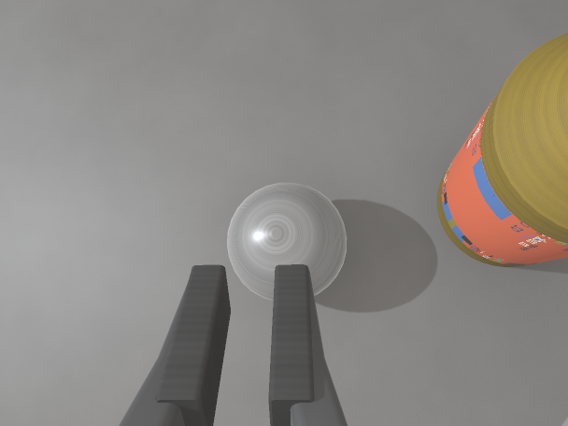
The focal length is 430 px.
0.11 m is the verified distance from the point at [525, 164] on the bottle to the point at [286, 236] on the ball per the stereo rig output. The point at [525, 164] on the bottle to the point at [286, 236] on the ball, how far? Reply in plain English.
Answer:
It's 0.11 m.
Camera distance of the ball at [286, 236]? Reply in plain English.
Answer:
It's 0.215 m away.
